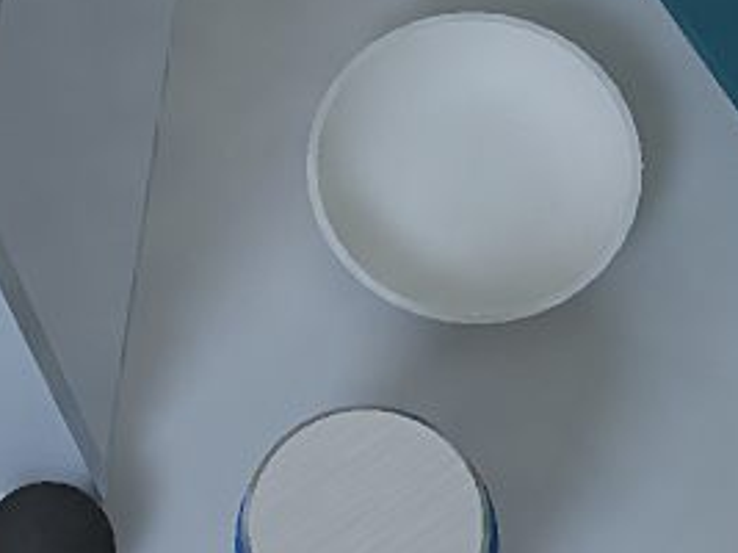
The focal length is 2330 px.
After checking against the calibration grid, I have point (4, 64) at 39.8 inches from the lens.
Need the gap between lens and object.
39.8 inches.
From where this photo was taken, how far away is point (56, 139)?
39.3 inches.
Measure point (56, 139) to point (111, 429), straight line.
5.1 inches.
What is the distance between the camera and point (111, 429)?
37.9 inches.
